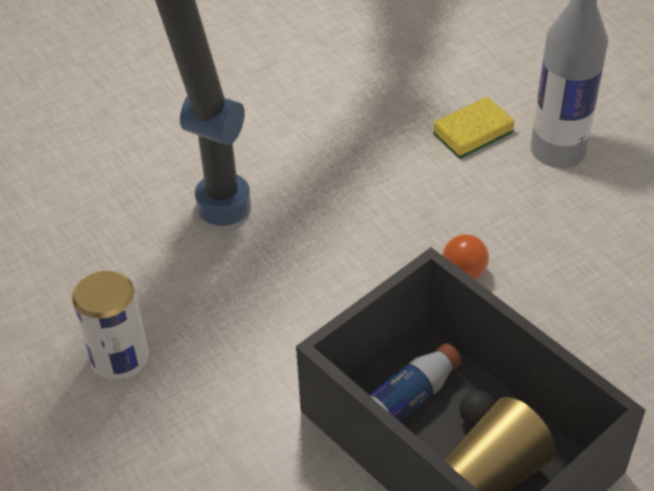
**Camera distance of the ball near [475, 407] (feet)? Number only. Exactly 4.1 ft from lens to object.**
4.1

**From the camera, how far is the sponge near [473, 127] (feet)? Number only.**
5.1

